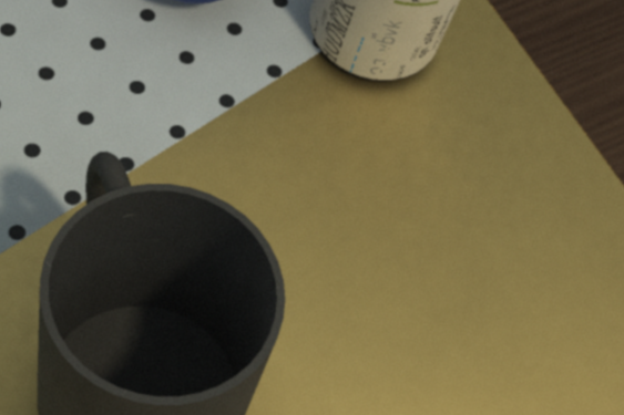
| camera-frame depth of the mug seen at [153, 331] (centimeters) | 56.7 |
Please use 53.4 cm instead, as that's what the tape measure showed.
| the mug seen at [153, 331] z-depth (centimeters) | 53.4 |
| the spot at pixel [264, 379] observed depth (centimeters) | 53.7 |
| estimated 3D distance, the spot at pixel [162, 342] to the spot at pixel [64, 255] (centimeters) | 9 |
